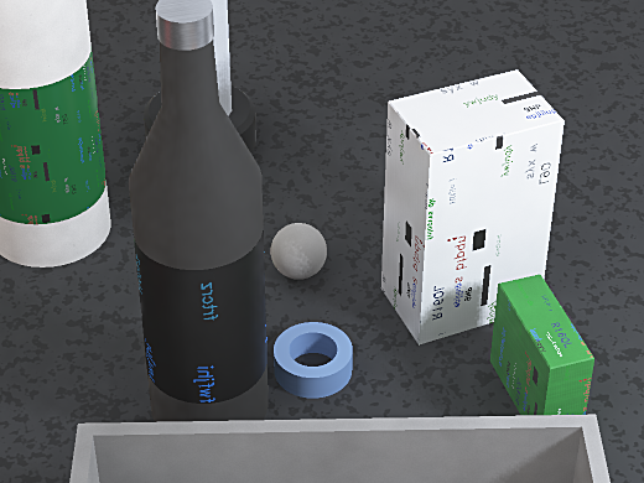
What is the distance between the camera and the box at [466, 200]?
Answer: 0.969 m
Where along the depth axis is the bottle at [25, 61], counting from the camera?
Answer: 0.984 m
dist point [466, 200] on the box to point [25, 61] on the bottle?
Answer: 0.296 m
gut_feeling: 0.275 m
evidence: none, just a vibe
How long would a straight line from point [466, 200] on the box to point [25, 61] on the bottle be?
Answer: 0.296 m
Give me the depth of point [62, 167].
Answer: 1.048 m
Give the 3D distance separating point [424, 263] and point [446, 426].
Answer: 0.142 m
